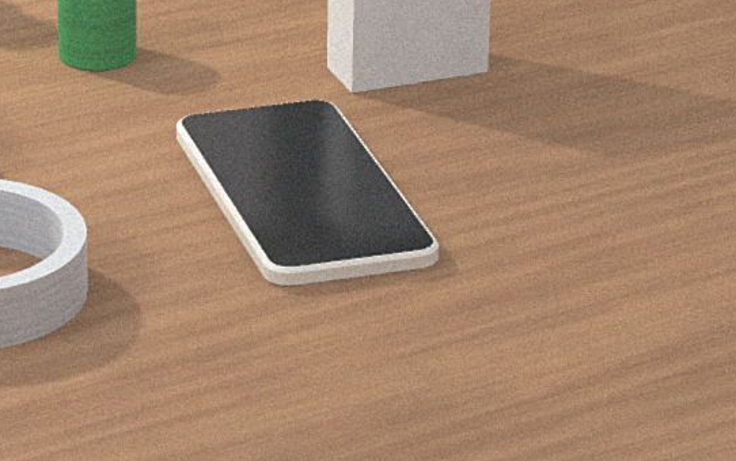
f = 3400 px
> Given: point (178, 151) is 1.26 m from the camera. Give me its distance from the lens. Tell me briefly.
That's 1.26 m.
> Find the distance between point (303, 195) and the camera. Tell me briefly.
Depth: 1.21 m.
